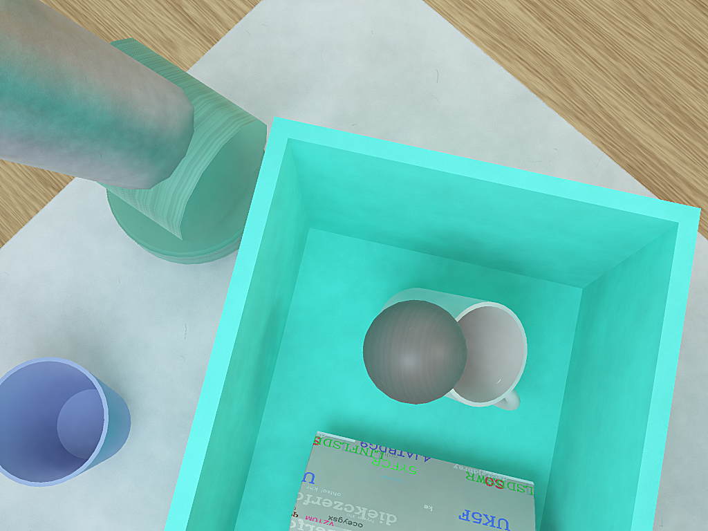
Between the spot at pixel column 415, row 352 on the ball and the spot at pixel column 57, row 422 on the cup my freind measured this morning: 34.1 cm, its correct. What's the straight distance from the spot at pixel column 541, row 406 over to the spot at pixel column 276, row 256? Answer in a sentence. As the crow flies, the spot at pixel column 541, row 406 to the spot at pixel column 276, row 256 is 26.8 cm.
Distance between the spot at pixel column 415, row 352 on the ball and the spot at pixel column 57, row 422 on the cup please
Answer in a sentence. The Euclidean distance from the spot at pixel column 415, row 352 on the ball to the spot at pixel column 57, row 422 on the cup measures 34.1 cm.
